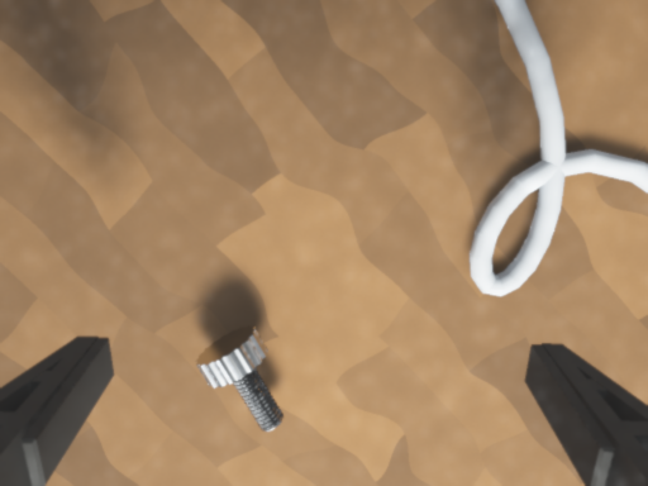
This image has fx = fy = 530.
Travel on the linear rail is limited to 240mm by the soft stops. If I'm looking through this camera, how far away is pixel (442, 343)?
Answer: 166mm or so.
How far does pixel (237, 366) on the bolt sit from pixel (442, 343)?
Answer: Close to 64mm.
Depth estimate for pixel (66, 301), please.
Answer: Its depth is about 156mm.
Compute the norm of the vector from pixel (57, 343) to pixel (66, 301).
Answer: approx 13mm
